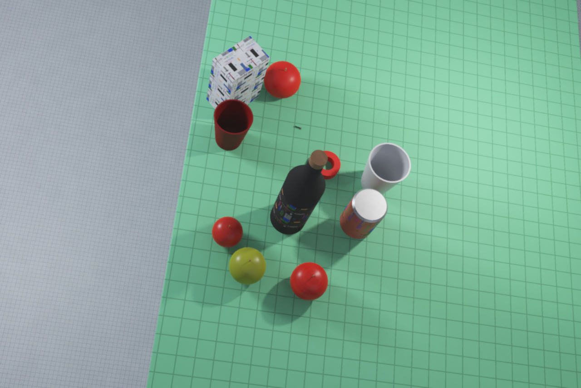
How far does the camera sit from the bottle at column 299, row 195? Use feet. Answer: 4 feet
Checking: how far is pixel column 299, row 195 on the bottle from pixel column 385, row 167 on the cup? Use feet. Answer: 1 foot
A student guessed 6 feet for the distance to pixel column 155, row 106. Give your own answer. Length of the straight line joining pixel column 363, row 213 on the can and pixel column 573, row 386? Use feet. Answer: 2 feet
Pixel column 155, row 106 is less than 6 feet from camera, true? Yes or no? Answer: no
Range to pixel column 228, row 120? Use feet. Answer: 5 feet
